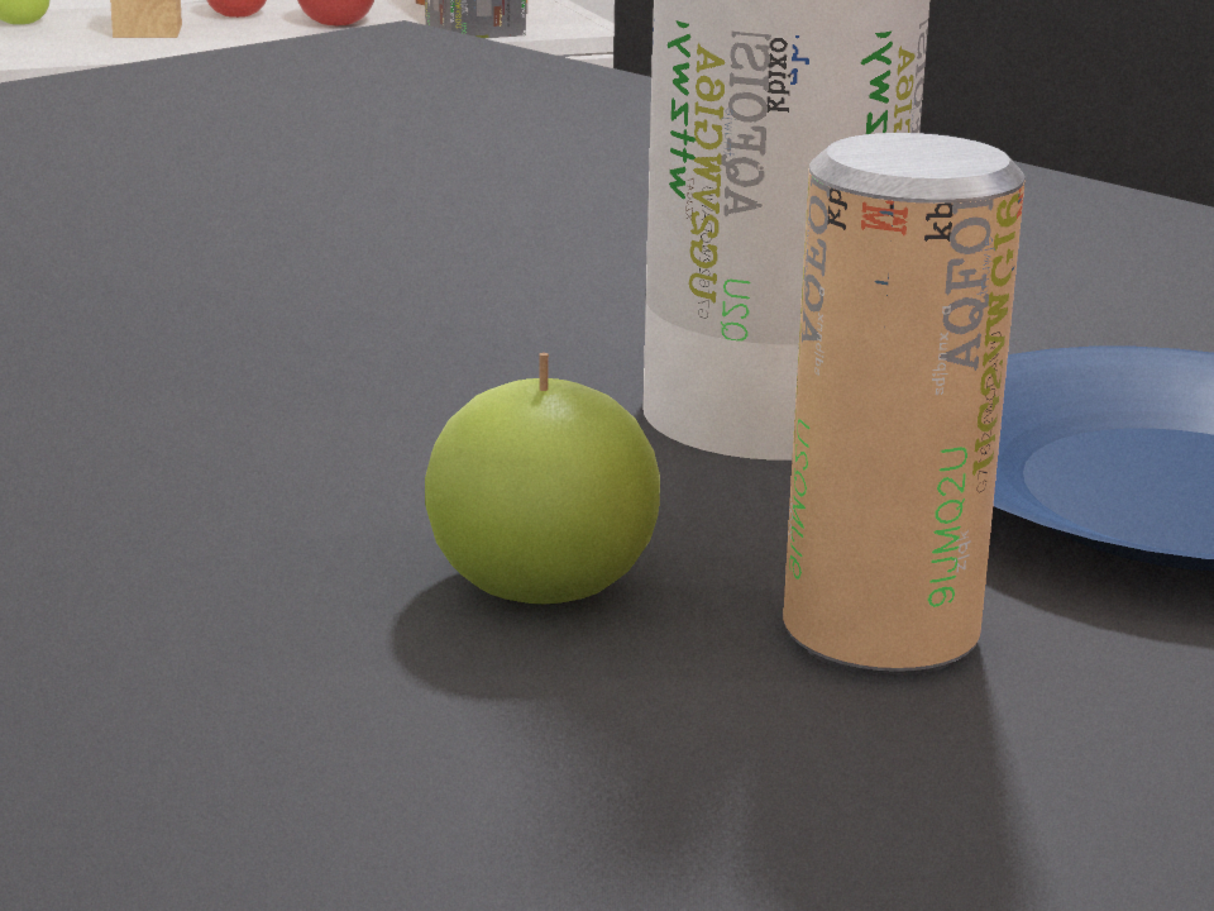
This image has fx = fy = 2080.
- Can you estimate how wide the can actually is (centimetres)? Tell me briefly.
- Roughly 5.2 centimetres.
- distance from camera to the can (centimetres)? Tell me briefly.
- Estimated at 51.2 centimetres.
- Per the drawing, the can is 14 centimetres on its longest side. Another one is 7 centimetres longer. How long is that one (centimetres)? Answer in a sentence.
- That comes to 21 centimetres.
